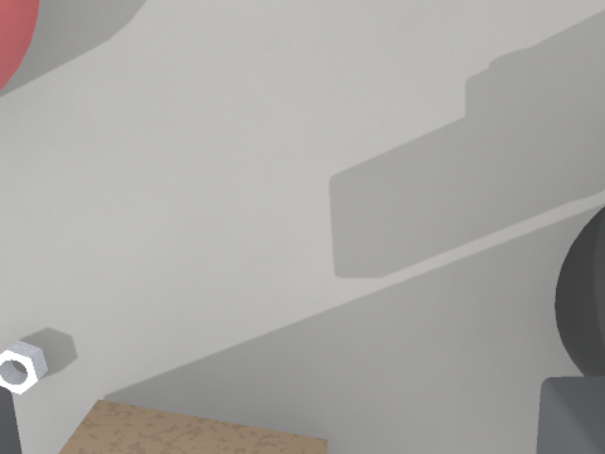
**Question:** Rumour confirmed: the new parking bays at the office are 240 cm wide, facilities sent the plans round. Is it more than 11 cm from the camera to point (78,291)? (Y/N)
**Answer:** Y

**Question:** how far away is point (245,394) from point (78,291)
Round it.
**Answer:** 4 cm

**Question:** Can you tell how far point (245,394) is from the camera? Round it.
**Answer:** 14 cm

